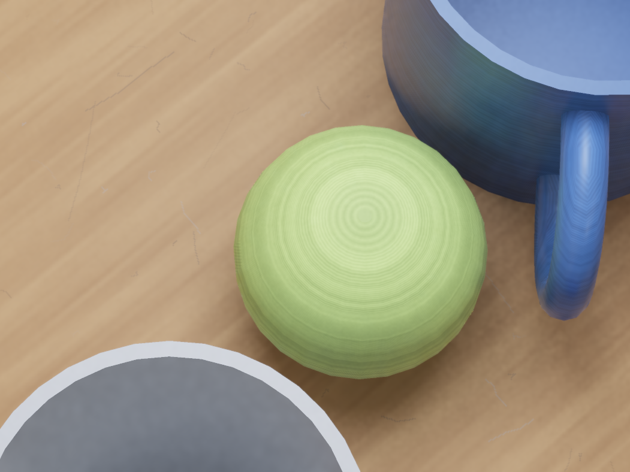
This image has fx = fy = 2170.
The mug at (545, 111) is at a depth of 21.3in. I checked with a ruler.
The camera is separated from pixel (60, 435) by 20.4in.
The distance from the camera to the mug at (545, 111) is 21.3in.
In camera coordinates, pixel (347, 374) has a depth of 22.2in.
